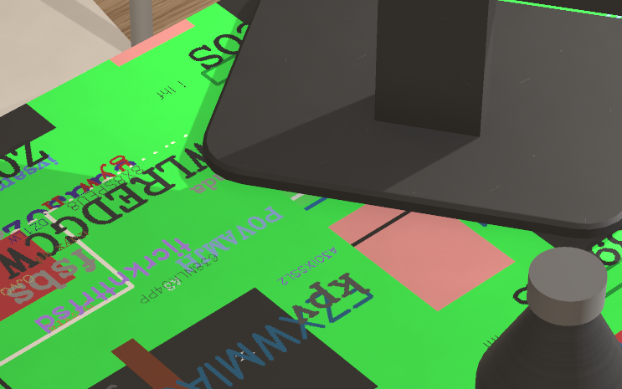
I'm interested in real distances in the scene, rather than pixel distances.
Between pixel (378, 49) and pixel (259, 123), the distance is 8 cm.
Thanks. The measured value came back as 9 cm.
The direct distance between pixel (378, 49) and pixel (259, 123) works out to 9 cm.
